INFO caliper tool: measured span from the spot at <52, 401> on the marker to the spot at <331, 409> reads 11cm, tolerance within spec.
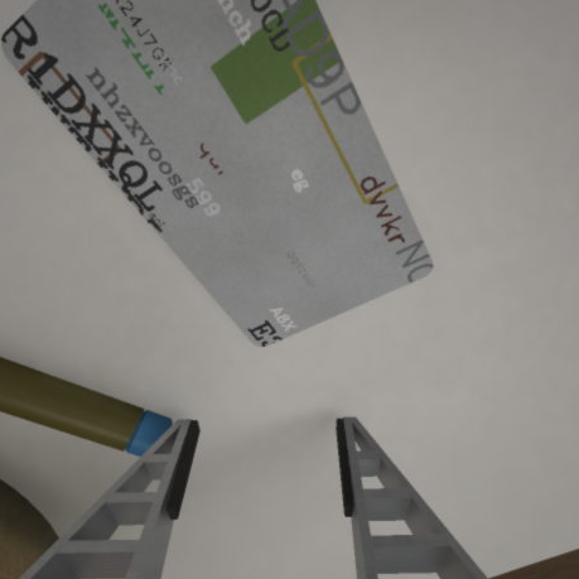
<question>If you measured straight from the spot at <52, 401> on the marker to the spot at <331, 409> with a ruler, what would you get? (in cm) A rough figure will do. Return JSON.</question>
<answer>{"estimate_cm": 11}</answer>
